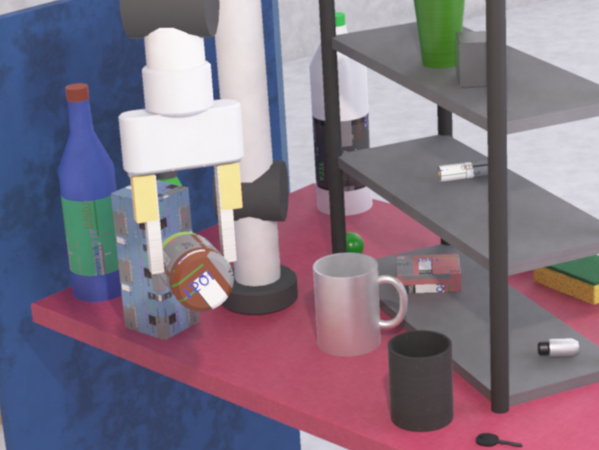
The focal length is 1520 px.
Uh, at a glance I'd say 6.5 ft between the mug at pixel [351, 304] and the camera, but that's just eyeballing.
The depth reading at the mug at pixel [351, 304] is 6.2 ft.
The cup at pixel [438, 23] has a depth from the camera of 6 ft.
